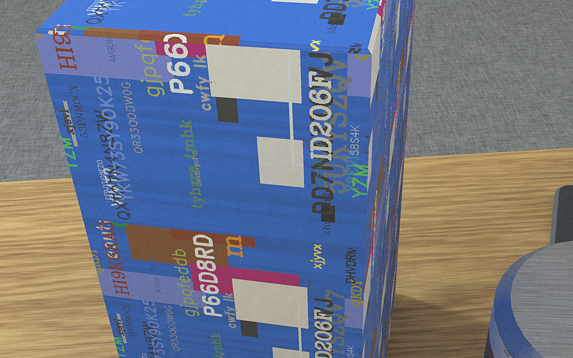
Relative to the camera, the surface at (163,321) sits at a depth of 0.188m.
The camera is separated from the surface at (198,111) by 0.147m.
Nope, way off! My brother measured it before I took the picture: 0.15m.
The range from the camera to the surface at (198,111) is 0.15m.
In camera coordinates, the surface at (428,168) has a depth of 0.475m.
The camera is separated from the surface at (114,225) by 0.174m.
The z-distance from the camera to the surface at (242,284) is 0.177m.
